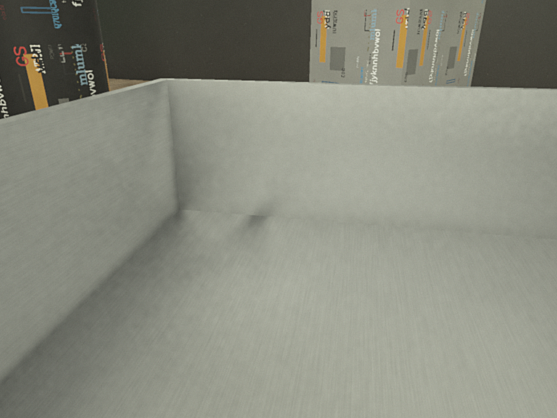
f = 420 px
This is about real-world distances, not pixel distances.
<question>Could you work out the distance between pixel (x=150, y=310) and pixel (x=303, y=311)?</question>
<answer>Close to 5.8 cm.</answer>
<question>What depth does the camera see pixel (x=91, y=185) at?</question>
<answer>16.2 cm.</answer>
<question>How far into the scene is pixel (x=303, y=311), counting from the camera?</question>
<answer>The depth is 15.9 cm.</answer>
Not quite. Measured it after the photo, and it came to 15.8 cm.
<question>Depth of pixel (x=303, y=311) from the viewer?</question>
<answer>That's 15.8 cm.</answer>
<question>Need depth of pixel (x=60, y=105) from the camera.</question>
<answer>14.6 cm from the camera.</answer>
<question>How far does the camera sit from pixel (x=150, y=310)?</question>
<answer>The depth is 15.9 cm.</answer>
